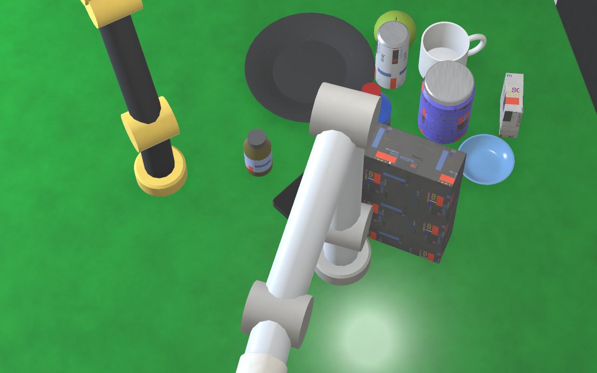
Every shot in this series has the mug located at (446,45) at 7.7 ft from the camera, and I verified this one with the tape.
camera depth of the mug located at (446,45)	7.7 ft.
